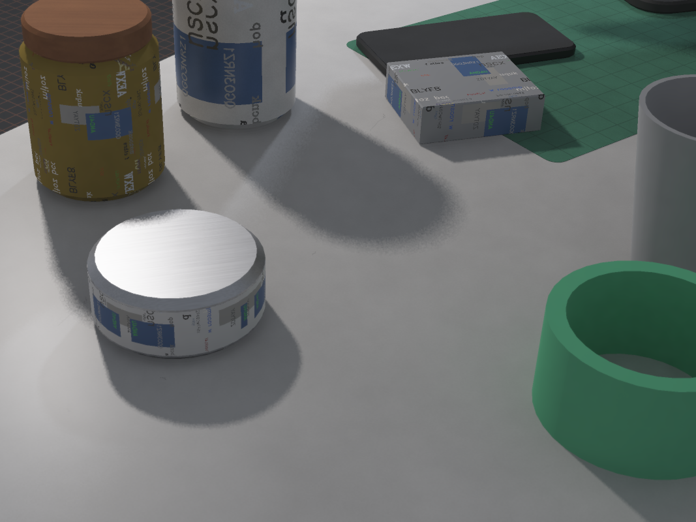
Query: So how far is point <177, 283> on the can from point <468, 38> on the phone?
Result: ~393 millimetres
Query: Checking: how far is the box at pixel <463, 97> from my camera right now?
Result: ~727 millimetres
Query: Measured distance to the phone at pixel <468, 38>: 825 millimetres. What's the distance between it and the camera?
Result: 825 millimetres
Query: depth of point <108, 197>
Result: ~635 millimetres
